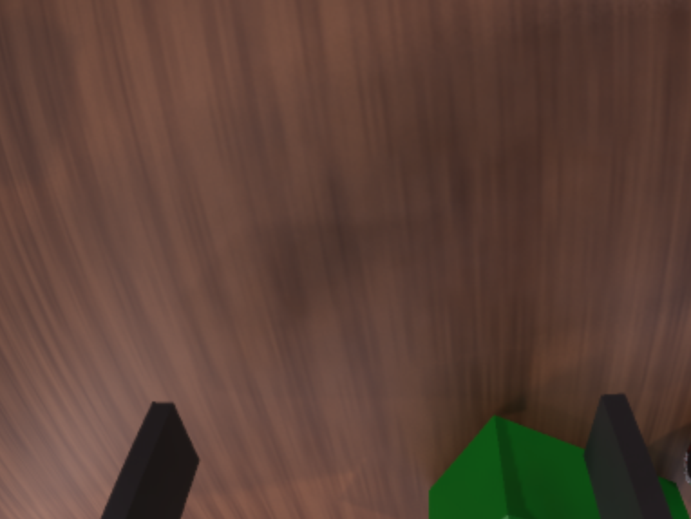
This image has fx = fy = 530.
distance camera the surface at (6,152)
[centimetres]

Roughly 12.9 centimeters

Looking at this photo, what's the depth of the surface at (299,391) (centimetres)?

Roughly 15.4 centimeters

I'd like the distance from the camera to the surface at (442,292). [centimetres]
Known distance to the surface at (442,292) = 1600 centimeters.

Roughly 13.3 centimeters. The 1600 centimeters figure must have the wrong number or unit.

